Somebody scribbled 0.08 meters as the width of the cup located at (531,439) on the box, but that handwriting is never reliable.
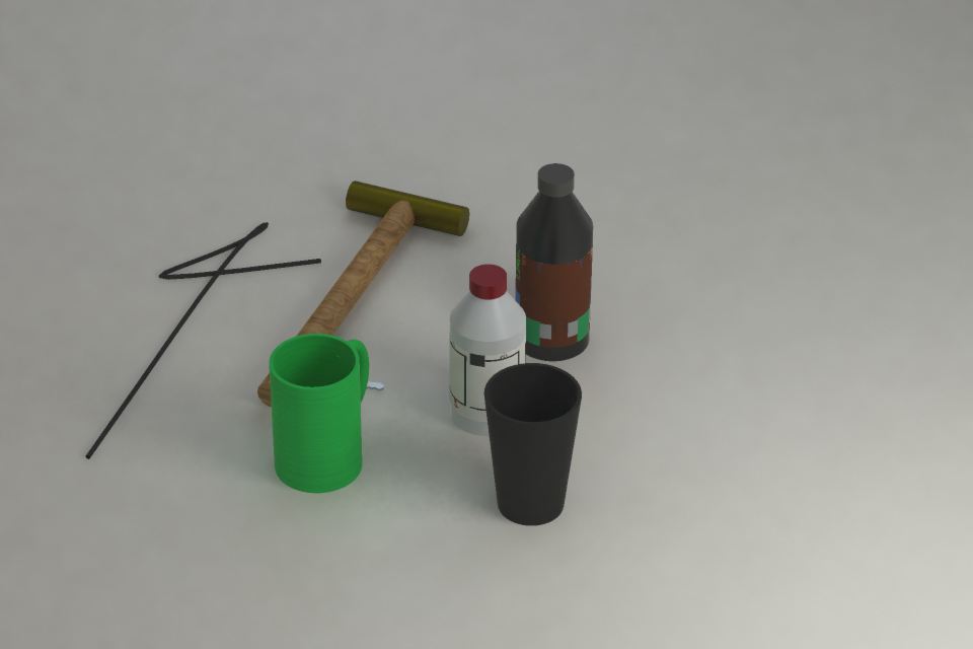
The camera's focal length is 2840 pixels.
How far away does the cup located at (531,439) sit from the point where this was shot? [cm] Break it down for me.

True size: about 6.3 cm
Edges: (491, 444), (573, 444)
Apparent size = 573 - 491 = 82 px
Distance from the camera = focal length * true size / apparent size = 2840 * 6.3 / 82 = 218.2 cm
